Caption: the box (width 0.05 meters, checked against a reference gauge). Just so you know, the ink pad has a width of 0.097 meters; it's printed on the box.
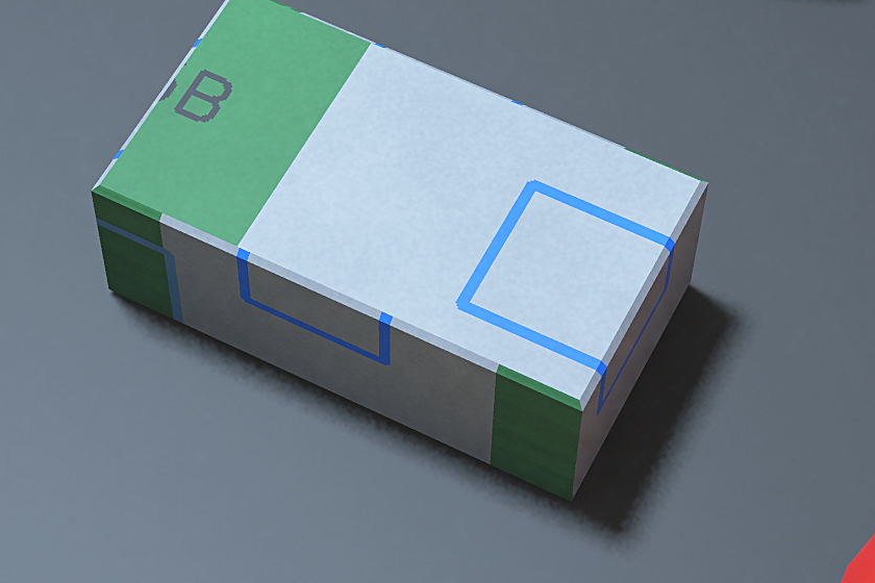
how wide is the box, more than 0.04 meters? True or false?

true

